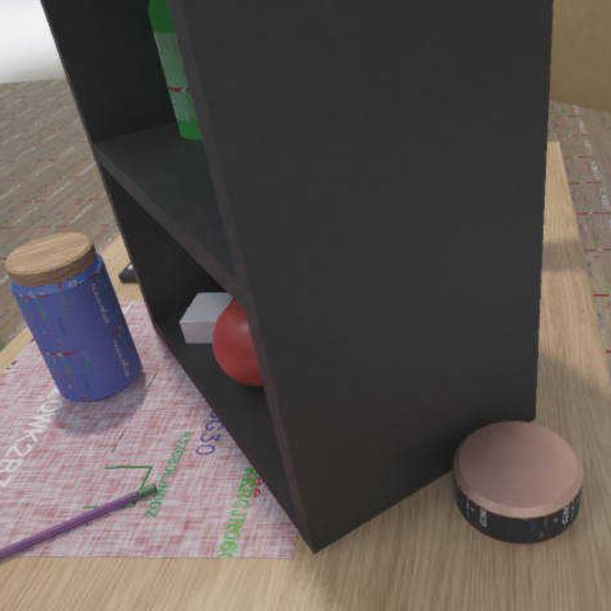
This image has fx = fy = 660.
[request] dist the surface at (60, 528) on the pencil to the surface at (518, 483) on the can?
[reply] 32.3 cm
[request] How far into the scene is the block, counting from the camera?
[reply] 61.7 cm
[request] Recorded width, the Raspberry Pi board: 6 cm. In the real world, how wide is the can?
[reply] 8.1 cm
